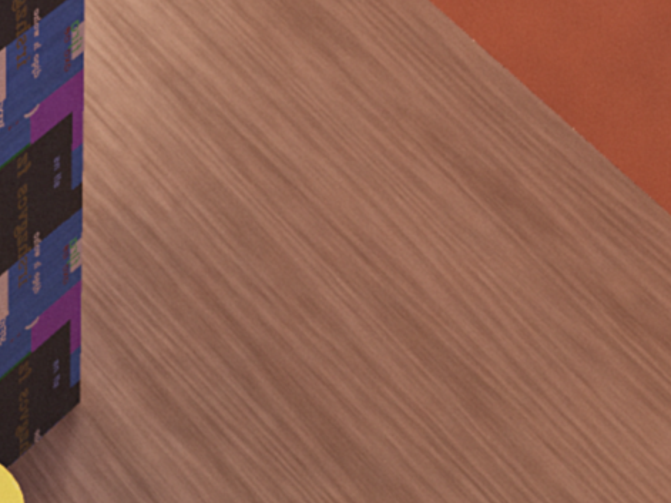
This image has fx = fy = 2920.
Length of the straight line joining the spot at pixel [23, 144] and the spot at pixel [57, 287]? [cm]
It's about 5.1 cm.
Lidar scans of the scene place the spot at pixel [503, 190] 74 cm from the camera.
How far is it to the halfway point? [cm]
That would be 37 cm.
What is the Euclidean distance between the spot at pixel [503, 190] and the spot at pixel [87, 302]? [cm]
11.3 cm
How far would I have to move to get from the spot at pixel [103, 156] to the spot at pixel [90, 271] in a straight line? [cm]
I get 4.3 cm.
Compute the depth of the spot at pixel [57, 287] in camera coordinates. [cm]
Depth: 63.9 cm.
